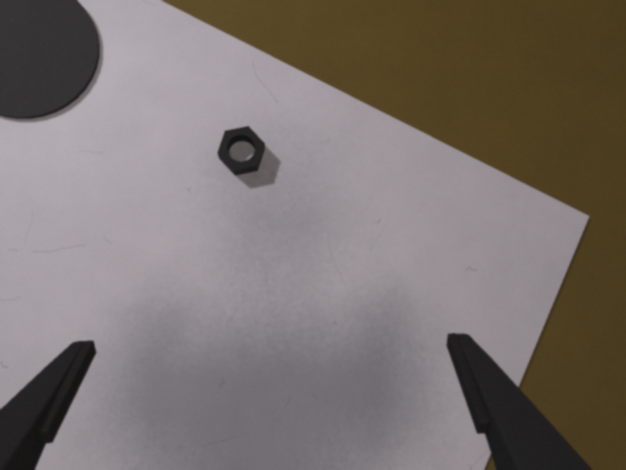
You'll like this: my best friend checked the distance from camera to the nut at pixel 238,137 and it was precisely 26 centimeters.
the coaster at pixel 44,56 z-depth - 26.2 centimeters
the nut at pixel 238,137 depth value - 26 centimeters
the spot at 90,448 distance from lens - 24.2 centimeters
